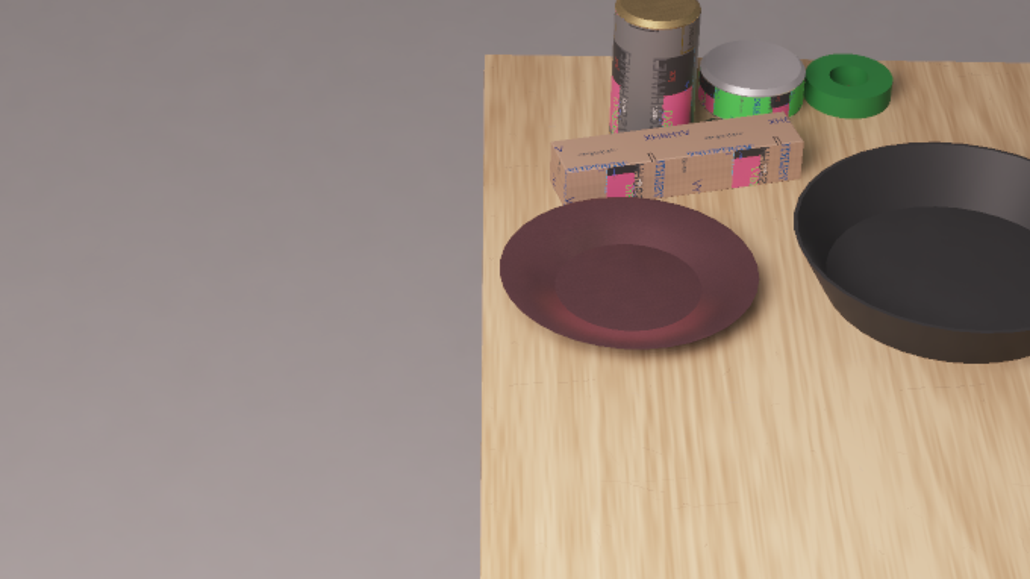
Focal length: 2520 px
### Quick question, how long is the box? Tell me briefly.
0.2 metres, roughly.

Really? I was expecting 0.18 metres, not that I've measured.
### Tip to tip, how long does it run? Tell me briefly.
0.2 metres, roughly.

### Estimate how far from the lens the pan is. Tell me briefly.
Approximately 1.88 metres.

